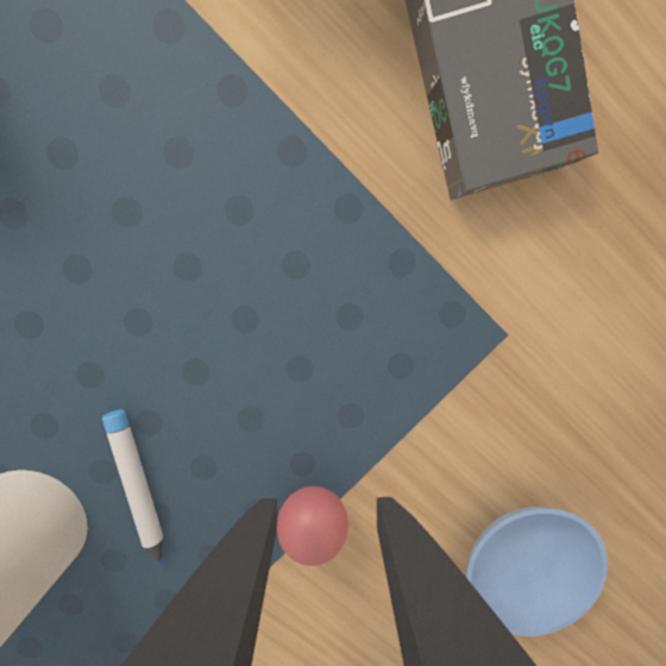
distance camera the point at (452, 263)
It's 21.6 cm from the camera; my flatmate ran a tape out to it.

21.6 cm

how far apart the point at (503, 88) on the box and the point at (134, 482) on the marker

~27.9 cm

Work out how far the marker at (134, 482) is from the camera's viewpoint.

~21.7 cm

